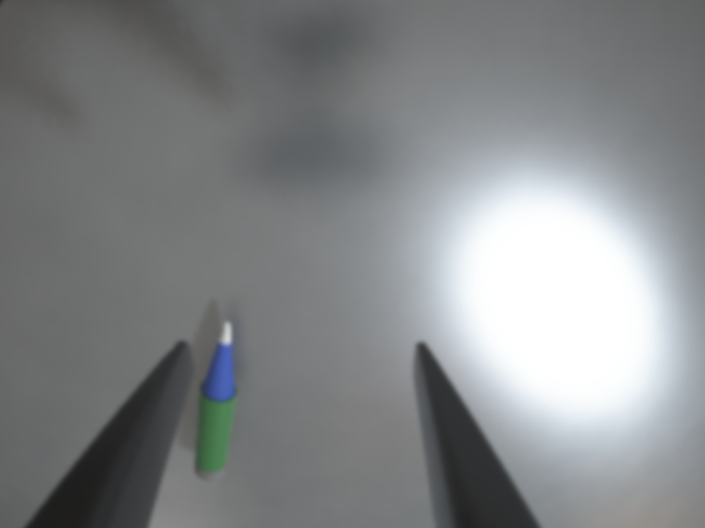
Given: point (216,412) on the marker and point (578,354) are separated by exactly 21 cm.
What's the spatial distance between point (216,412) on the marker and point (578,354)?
The answer is 21 cm.
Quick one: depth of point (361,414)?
Depth: 26.1 cm.
